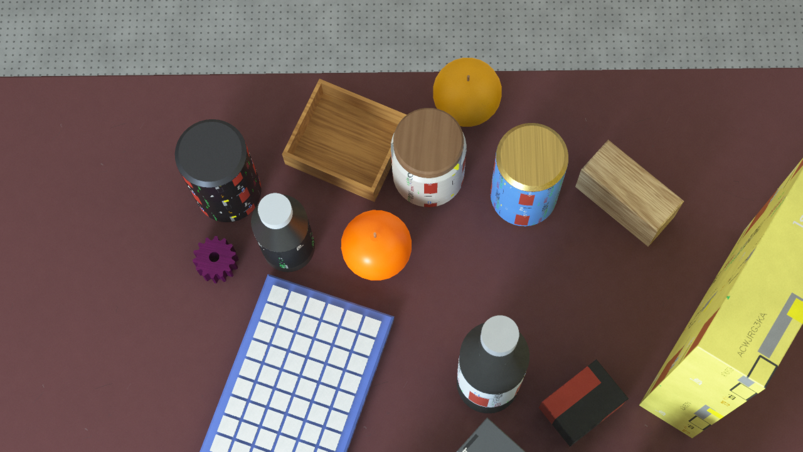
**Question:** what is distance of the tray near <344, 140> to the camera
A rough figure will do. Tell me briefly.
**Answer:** Depth: 137 centimeters.

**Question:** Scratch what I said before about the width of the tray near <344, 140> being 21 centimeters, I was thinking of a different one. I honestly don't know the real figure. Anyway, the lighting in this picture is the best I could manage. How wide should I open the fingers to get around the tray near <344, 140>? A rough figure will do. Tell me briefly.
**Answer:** Probably around 10 centimeters.

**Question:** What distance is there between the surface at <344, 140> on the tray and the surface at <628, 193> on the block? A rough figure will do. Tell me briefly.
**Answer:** Just about 29 centimeters.

